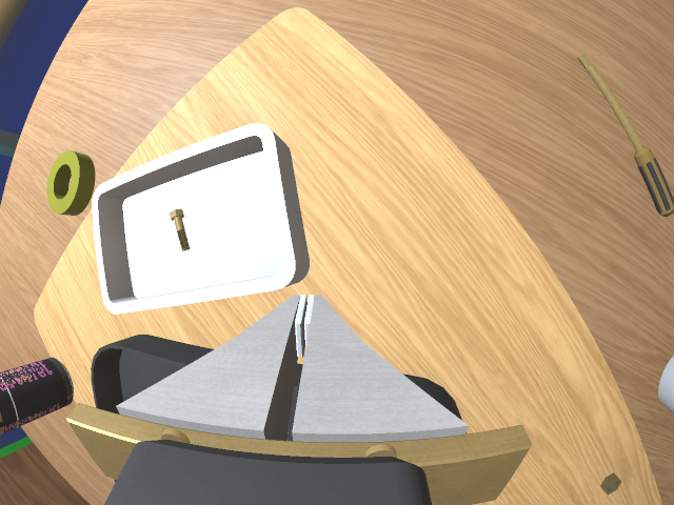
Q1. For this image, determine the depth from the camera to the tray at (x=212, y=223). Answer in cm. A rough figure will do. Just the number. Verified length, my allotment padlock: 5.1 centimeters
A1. 21

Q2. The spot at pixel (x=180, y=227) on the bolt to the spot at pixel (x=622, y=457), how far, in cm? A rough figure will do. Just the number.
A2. 39

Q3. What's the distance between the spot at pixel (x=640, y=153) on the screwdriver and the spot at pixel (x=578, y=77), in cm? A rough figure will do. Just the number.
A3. 7

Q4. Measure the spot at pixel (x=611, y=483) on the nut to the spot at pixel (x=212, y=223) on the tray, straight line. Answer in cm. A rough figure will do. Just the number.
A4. 37

